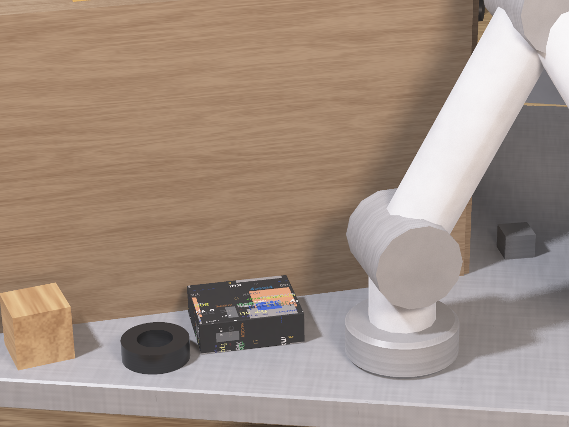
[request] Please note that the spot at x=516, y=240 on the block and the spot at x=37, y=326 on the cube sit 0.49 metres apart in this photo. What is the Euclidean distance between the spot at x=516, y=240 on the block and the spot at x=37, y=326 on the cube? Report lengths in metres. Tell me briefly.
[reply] Straight line: 0.49 meters.
